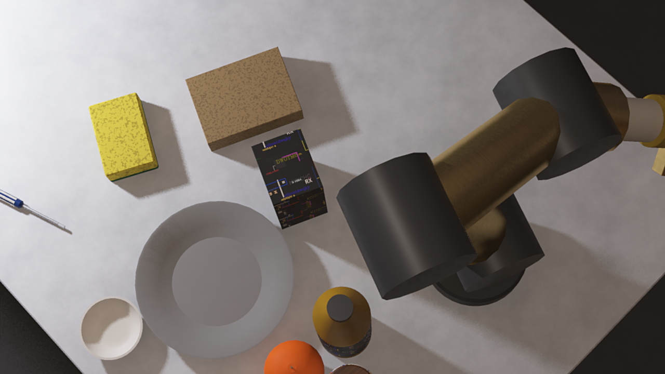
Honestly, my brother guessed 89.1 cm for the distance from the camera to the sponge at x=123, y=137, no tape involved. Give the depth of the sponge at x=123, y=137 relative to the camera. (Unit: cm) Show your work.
Physical span ~ 7.1 cm
Opposite edges: (97, 144), (148, 130)
Span in the image = sqrt((148 - 97)**2 + (144 - 130)**2) = 53 px
Focal length ~ 1020 px
Distance = focal length * physical span / span in the image = 1020 * 7.1 / 53 = 136.6 cm
